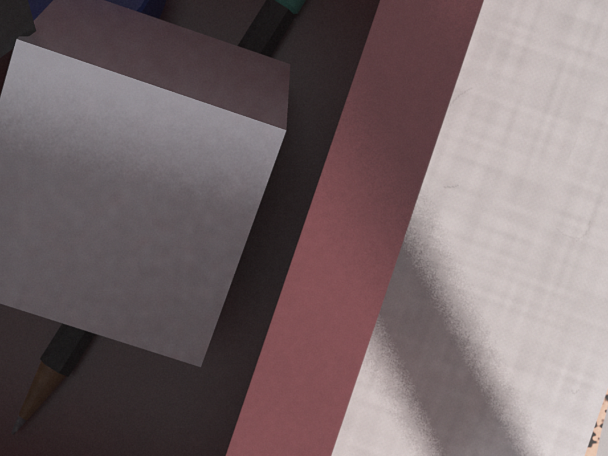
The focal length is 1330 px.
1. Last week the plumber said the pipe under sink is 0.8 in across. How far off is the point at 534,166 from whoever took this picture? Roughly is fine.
13 in
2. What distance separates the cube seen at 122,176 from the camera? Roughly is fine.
10 in
